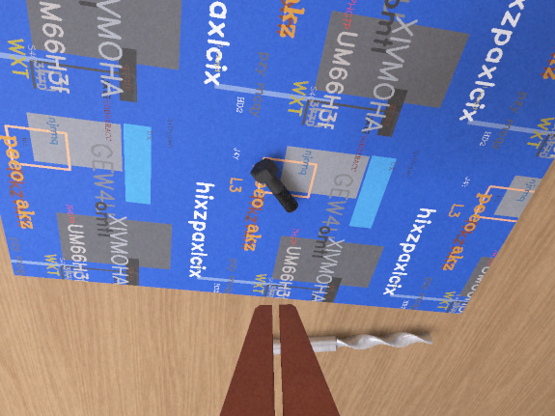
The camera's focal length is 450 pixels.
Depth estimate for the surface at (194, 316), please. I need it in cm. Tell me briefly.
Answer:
Looks like 25.3 cm.
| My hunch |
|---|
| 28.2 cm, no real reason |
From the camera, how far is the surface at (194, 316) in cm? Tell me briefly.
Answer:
I'd say 25.3 cm.
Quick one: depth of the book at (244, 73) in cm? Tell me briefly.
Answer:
About 15.9 cm.
